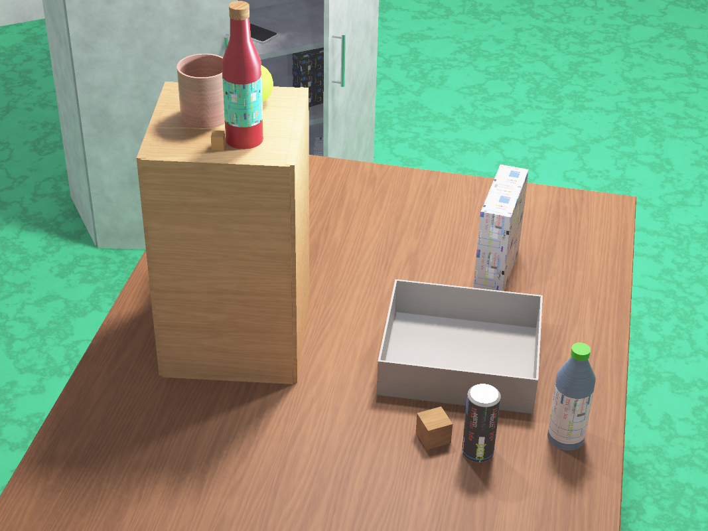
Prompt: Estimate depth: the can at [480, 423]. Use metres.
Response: 1.96 meters

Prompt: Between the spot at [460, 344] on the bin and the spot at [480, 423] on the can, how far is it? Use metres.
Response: 0.31 meters

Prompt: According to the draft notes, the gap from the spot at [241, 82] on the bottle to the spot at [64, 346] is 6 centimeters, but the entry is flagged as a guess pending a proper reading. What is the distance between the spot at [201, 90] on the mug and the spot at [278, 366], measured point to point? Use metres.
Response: 0.51 meters

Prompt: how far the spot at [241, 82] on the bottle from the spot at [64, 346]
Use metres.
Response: 1.62 meters

